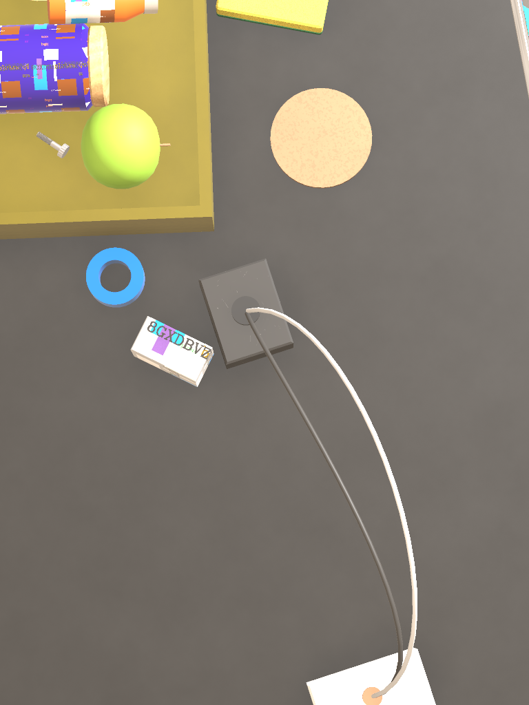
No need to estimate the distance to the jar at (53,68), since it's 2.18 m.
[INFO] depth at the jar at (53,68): 2.18 m
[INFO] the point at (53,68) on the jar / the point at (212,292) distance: 0.3 m
